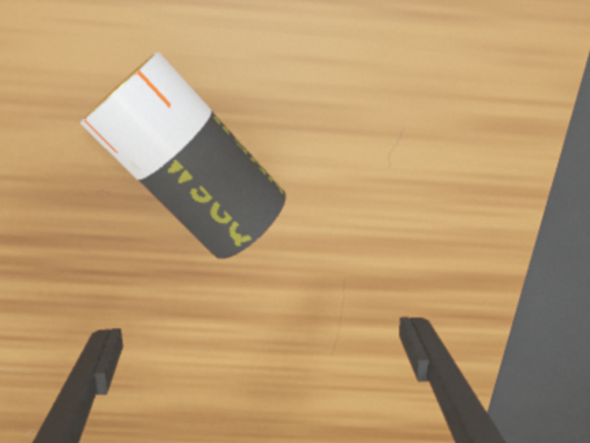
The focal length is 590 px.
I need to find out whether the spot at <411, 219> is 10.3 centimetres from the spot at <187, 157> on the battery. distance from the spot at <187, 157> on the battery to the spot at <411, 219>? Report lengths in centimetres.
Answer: 7.4 centimetres.
